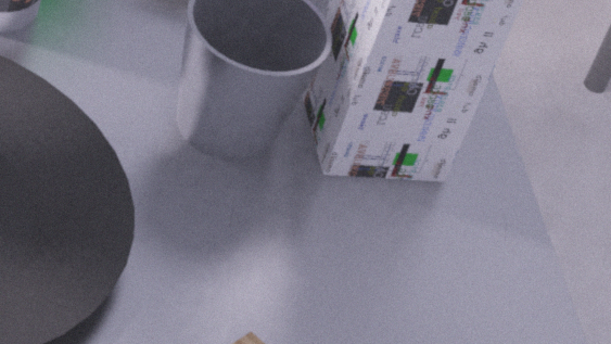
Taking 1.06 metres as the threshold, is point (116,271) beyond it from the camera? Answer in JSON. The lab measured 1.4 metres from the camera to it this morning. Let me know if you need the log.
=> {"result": true}
